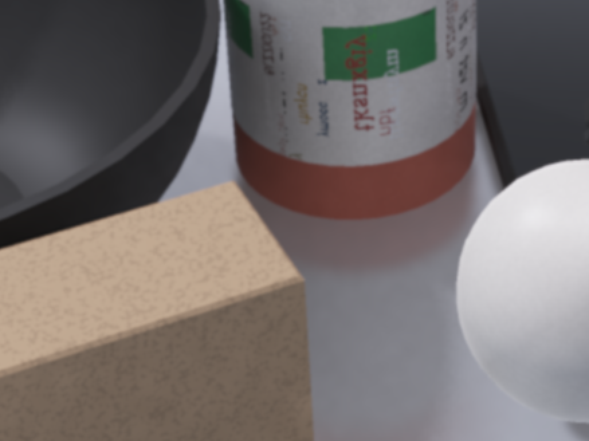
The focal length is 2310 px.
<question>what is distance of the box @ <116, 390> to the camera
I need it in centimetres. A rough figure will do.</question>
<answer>41 centimeters</answer>
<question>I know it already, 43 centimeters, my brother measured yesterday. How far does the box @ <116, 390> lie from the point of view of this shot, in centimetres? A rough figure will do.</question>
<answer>43 centimeters</answer>
